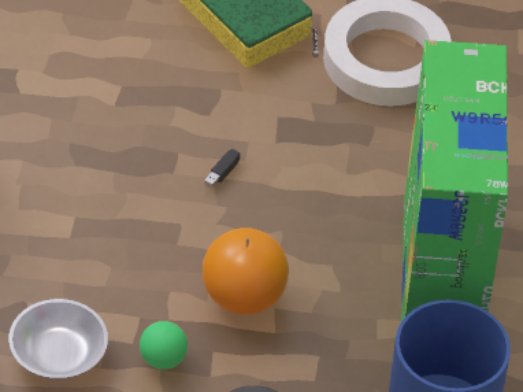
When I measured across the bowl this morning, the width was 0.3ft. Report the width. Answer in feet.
0.3
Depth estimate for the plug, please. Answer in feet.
9.6
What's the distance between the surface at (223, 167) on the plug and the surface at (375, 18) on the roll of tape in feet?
0.9
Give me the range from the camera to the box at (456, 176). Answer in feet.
8.6
